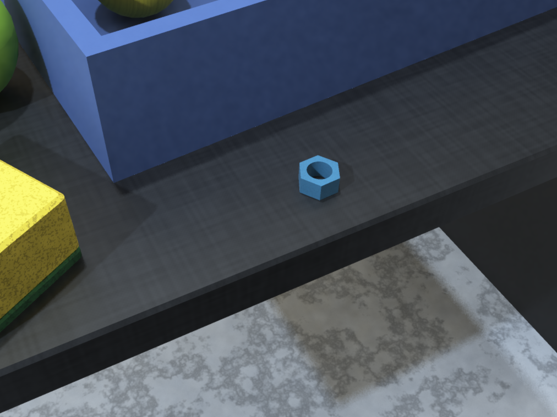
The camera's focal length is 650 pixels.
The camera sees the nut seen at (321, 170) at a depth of 0.333 metres.
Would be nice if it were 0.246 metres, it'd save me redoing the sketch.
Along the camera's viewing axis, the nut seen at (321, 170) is 0.333 metres out.
